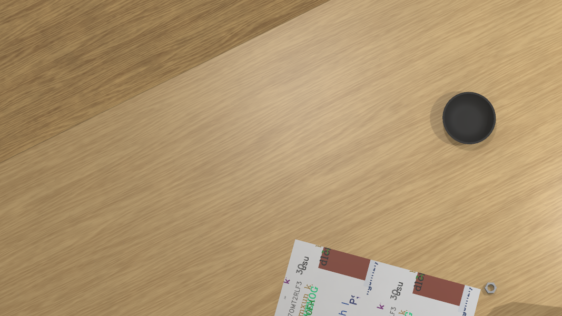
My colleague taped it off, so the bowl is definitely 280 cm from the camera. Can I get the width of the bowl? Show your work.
Distance = 280.0 cm (as stated)
Edges: (450, 99), (488, 136)
Size in the image = sqrt((488 - 450)**2 + (136 - 99)**2) = 53 px
Focal length ~ 1790 px
Physical size = distance * size in the image / focal length = 280.0 * 53 / 1790 = 8.3 cm
